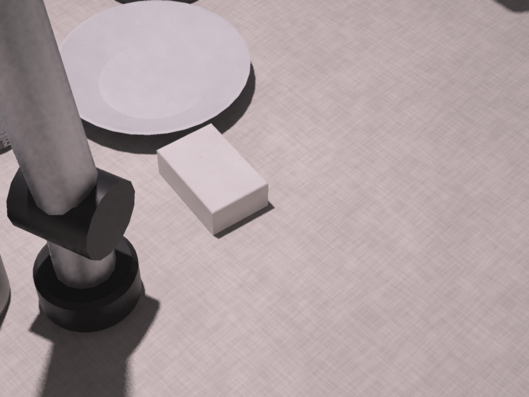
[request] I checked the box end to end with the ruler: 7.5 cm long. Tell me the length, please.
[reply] 7.5 cm.
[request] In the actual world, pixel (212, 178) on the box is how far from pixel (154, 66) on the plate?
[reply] ~14.7 cm.
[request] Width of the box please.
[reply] ~5.1 cm.
